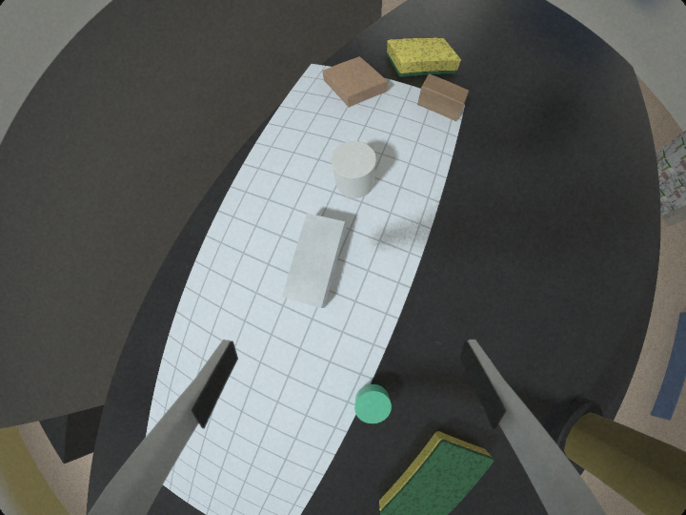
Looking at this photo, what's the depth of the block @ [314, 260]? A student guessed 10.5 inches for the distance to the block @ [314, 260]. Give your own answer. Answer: 9.3 inches.
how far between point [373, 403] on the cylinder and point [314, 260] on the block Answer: 5.4 inches.
